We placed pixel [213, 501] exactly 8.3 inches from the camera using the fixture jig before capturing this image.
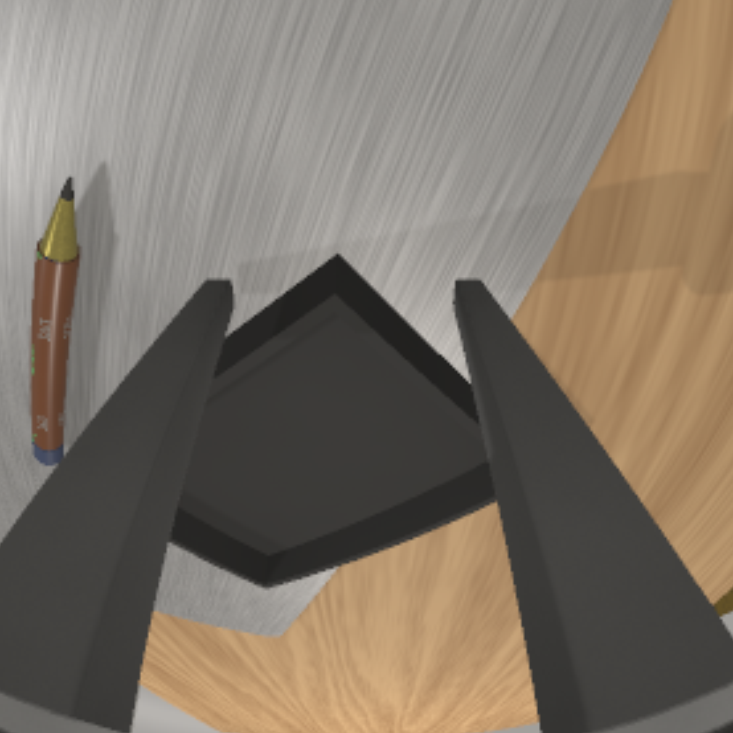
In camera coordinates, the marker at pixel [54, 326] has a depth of 5.4 inches.
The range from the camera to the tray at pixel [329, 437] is 7.1 inches.
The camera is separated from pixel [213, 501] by 8.3 inches.
